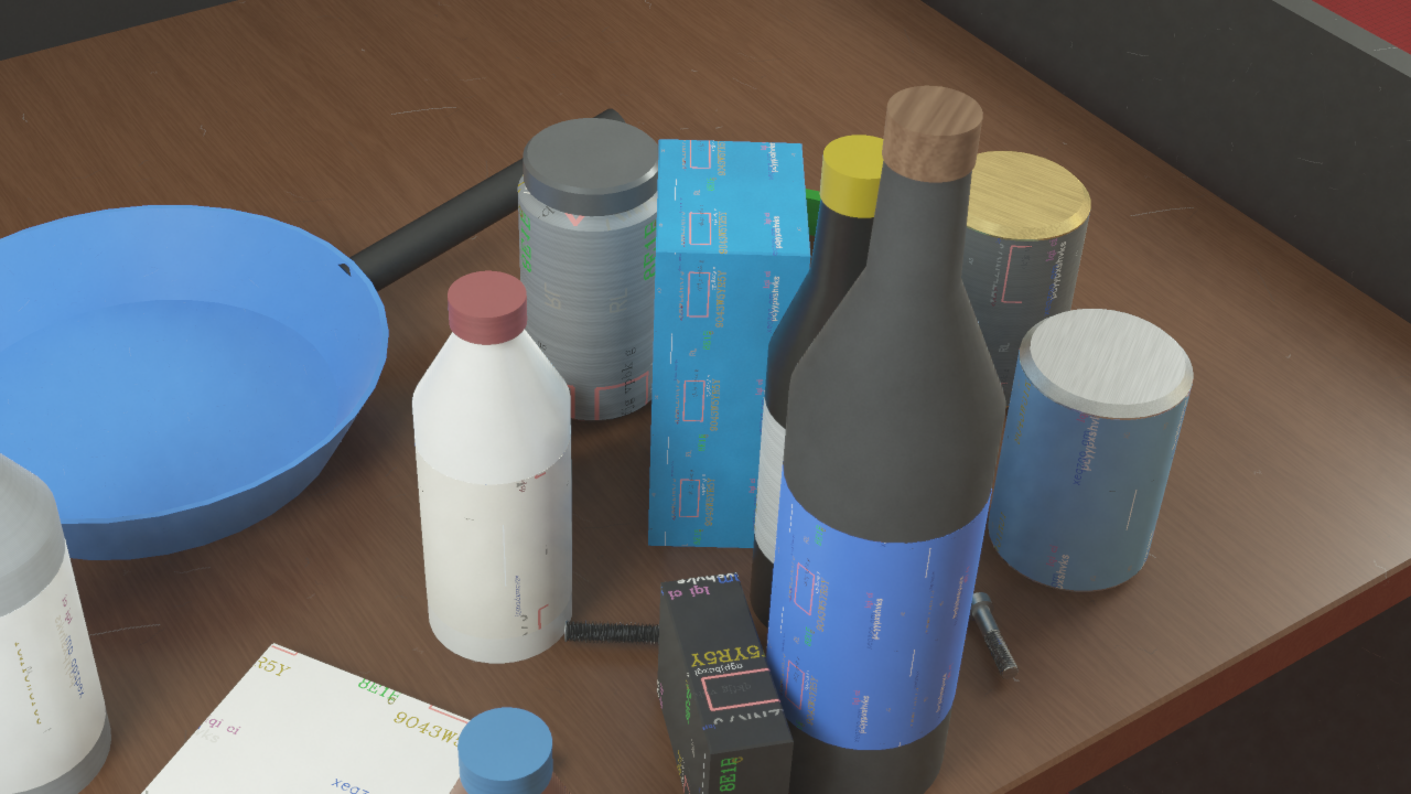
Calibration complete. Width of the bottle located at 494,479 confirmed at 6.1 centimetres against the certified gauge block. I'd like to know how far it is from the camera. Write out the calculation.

Real size ≈ 6.1 cm (given)
Edge pixels: (416, 468), (570, 466)
Apparent size = √((570 - 416)² + (468 - 466)²) = 154 px
Focal length ≈ 1910 px
Depth = focal length · real size / apparent size = 1910 · 6.1 / 154 = 75.7 cm
